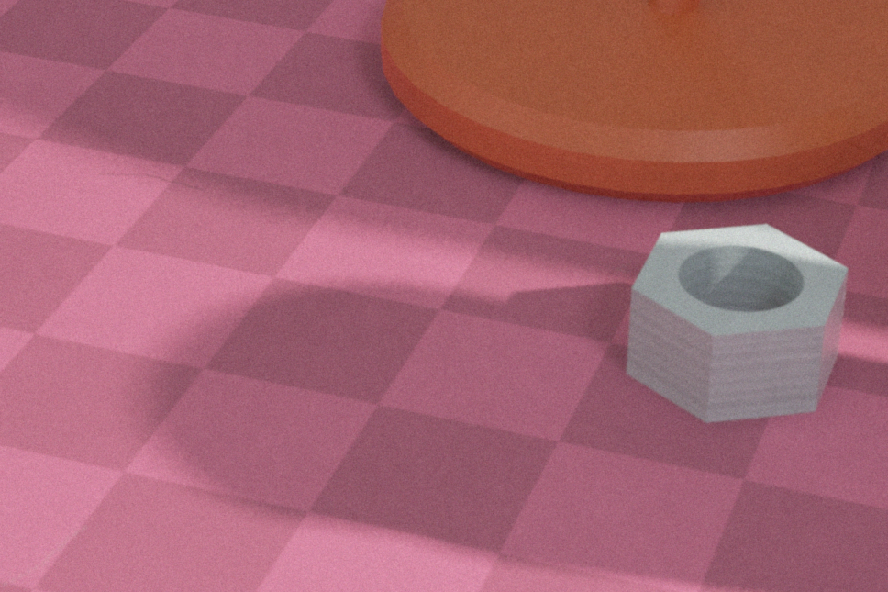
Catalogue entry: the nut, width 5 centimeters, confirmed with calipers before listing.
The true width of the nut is 5 centimeters.
